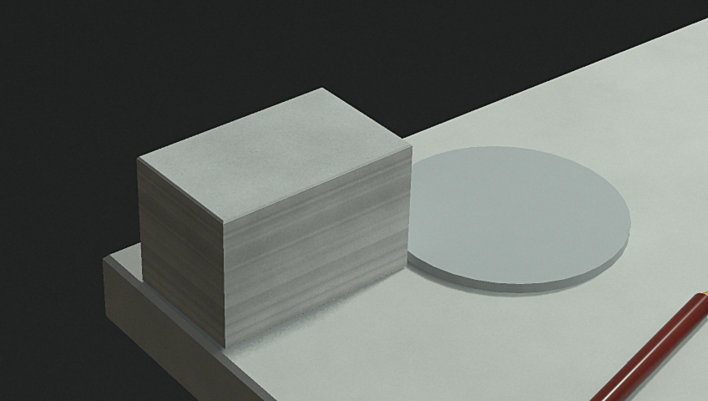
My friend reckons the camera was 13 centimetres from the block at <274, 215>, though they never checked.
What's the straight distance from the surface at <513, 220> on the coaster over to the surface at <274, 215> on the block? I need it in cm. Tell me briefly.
11.6 centimetres or so.
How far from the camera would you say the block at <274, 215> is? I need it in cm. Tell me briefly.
Approximately 60 centimetres.
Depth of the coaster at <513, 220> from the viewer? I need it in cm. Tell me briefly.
Roughly 67.8 centimetres from the viewpoint.
